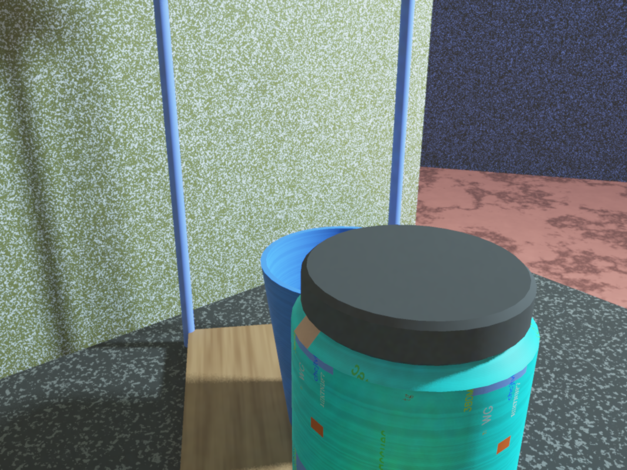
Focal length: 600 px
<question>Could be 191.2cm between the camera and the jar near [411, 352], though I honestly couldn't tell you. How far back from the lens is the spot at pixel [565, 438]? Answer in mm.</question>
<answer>357mm</answer>
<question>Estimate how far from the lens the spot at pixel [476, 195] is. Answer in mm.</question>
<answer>2700mm</answer>
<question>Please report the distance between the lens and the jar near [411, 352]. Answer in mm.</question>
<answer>171mm</answer>
